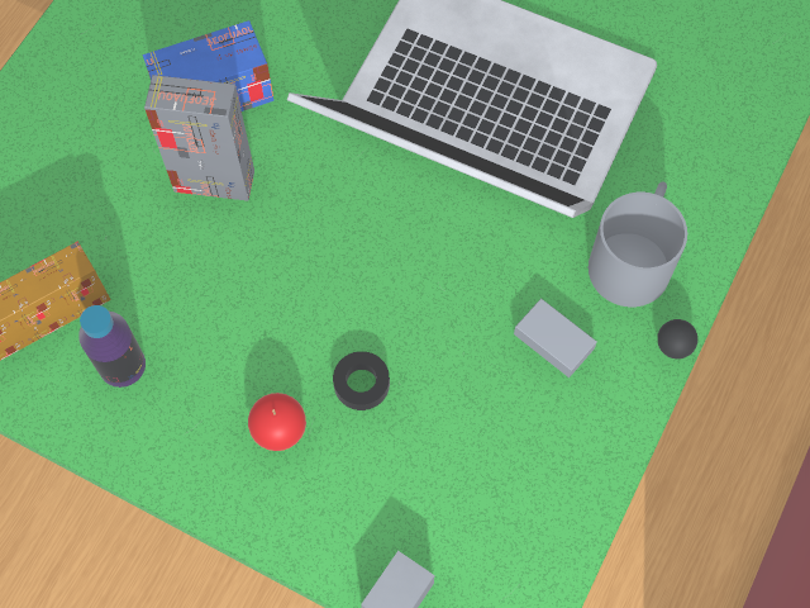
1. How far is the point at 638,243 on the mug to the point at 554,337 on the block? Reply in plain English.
Around 0.16 m, point to point.
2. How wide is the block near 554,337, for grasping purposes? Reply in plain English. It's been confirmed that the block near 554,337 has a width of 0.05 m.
It's 0.05 m.
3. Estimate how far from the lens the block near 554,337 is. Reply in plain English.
That's 1.4 m.
